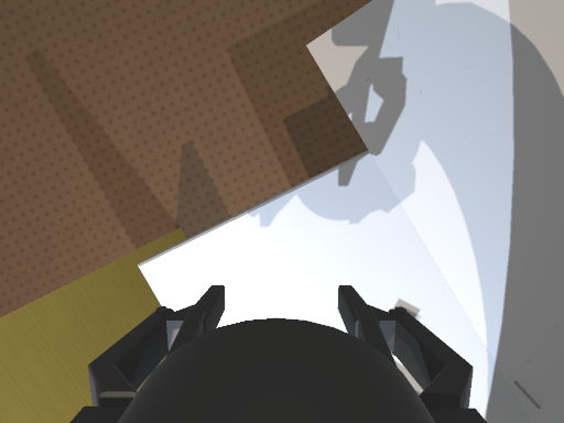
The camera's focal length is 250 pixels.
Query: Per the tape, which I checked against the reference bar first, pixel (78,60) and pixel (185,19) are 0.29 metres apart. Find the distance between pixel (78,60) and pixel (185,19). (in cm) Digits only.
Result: 29
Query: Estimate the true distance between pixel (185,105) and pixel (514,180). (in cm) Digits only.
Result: 69.5
